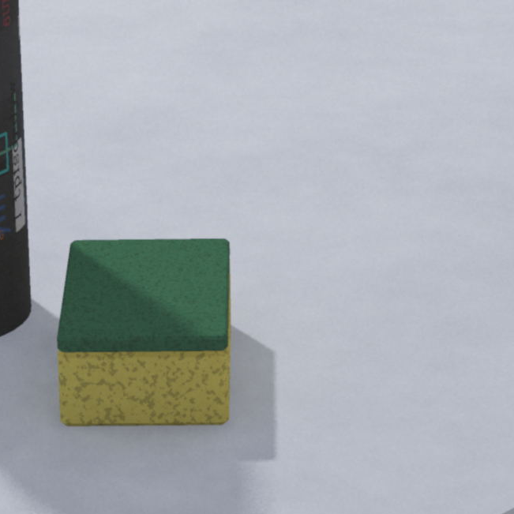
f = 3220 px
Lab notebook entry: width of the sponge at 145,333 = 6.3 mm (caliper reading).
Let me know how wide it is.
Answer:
That 6.3 mm doesn't fit this picture. I'd estimate 6.3 cm.
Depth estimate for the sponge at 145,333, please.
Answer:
around 117.4 cm
